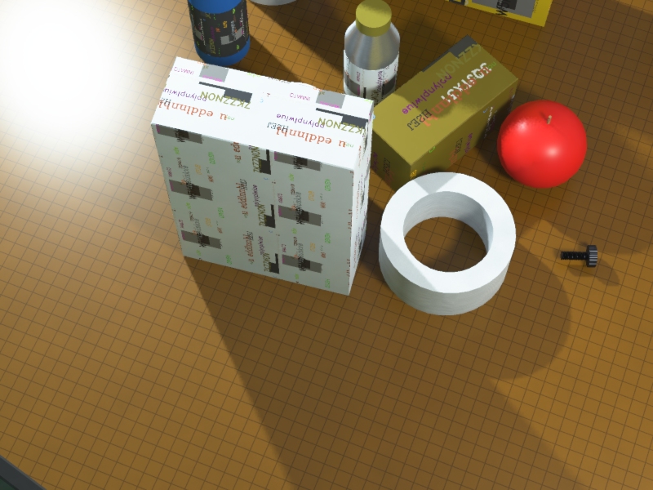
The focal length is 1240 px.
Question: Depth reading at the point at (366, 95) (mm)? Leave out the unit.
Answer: 1115

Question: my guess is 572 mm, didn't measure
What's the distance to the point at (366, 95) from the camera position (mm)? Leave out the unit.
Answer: 1115

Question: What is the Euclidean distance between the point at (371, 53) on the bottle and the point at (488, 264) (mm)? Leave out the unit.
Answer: 206

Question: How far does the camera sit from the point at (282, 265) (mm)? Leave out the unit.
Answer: 1045

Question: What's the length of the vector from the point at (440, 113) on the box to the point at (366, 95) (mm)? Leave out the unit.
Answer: 82

